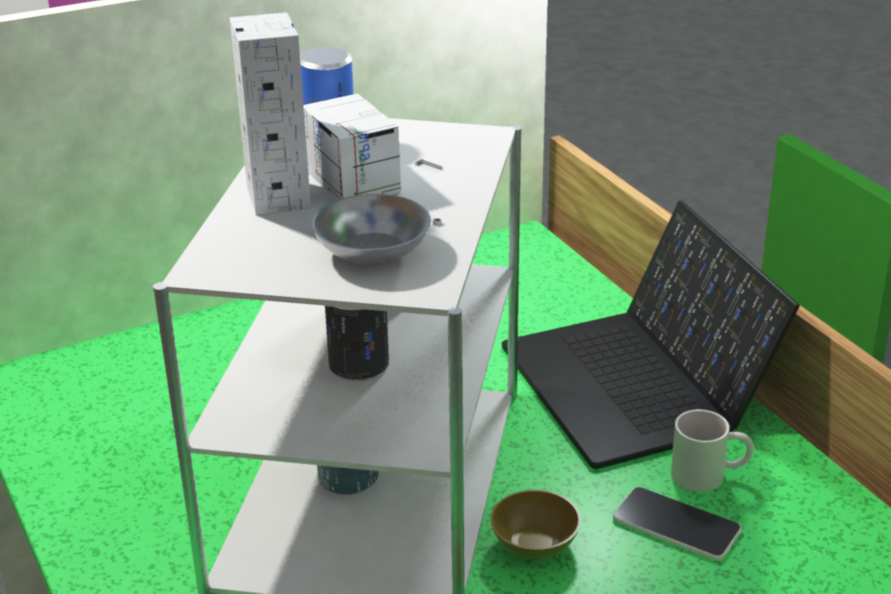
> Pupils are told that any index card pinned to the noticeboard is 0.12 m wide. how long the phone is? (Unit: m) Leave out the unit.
0.16
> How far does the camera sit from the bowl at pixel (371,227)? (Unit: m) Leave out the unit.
1.55
